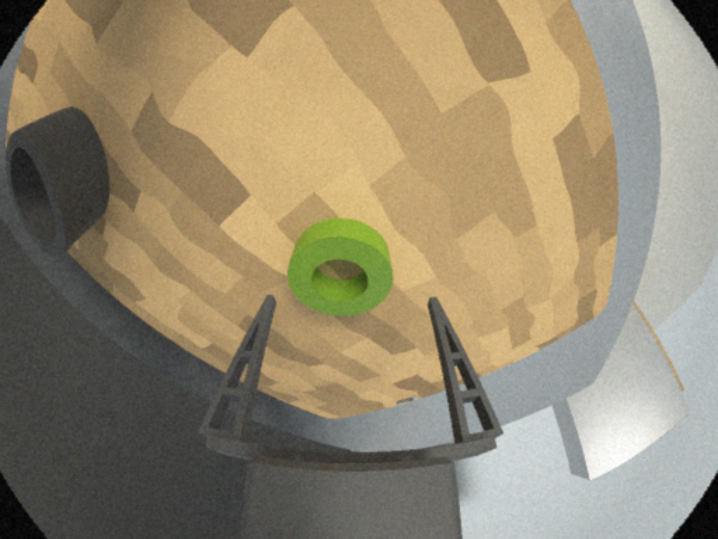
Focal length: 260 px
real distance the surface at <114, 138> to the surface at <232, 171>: 94 mm
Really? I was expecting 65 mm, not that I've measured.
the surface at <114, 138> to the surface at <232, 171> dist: 94 mm
